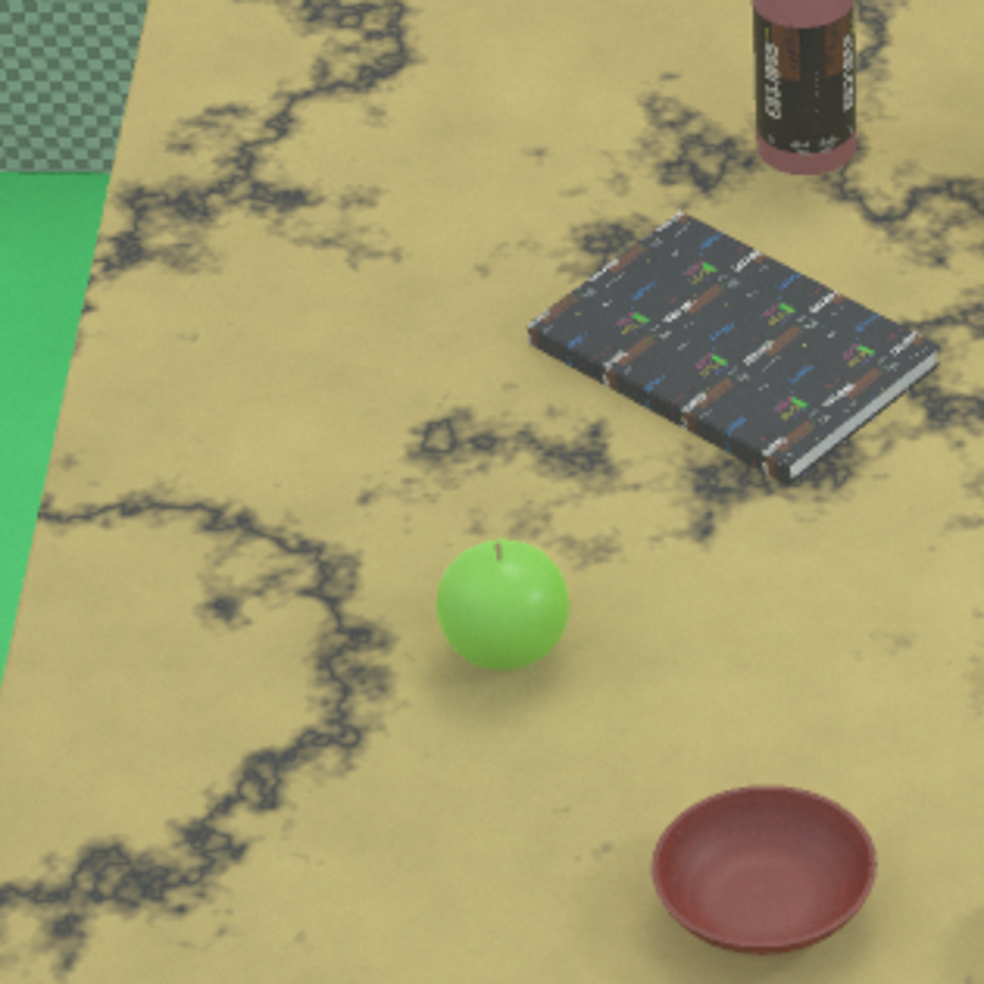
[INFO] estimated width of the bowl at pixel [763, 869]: 10 centimeters
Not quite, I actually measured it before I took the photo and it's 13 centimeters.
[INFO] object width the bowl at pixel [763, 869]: 13 centimeters
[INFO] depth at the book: 332 centimeters
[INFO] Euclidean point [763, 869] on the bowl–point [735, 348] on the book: 47 centimeters
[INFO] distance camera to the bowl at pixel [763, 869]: 300 centimeters
